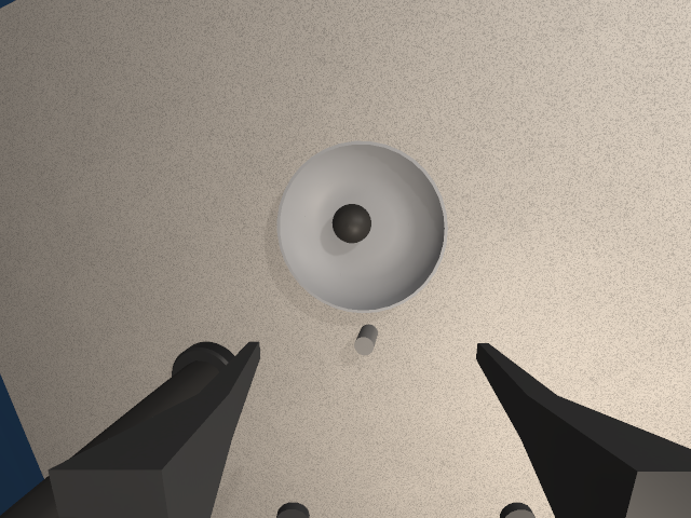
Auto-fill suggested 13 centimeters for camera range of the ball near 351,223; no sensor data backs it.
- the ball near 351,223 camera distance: 36 centimeters
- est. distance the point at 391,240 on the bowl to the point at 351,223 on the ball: 6 centimeters
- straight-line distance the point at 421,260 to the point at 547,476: 29 centimeters
